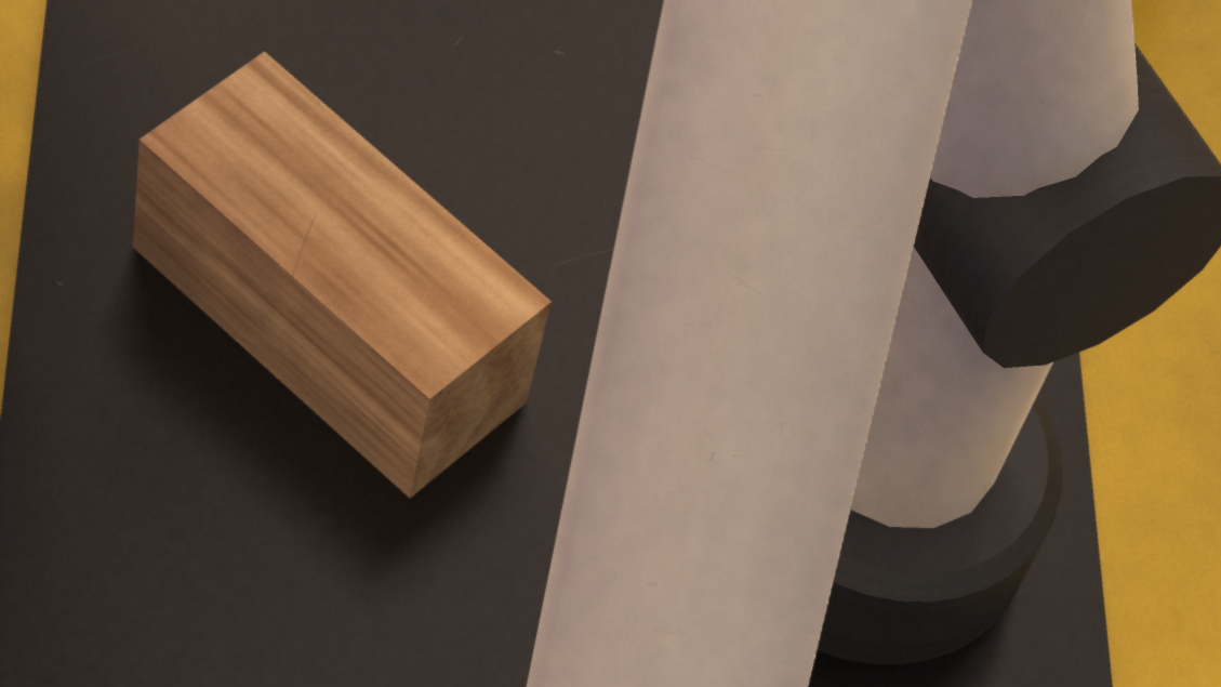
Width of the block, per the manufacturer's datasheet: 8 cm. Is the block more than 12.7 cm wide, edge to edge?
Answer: No.
